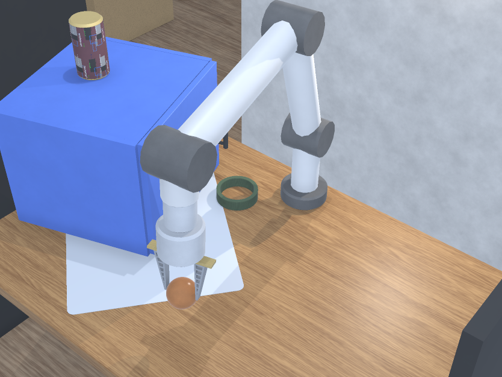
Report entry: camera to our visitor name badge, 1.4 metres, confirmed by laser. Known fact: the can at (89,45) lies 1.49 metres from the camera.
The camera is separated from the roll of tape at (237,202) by 1.66 metres.
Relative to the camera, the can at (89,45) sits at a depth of 1.49 metres.
